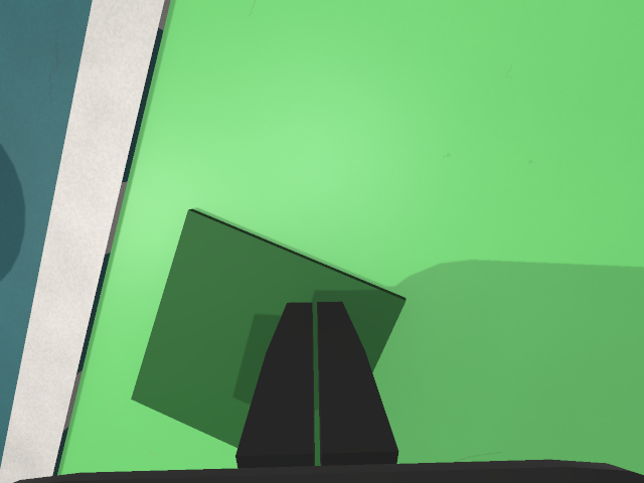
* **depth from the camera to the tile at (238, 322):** 0.111 meters
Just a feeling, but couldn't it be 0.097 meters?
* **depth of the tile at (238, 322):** 0.111 meters
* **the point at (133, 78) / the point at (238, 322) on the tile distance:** 0.066 meters
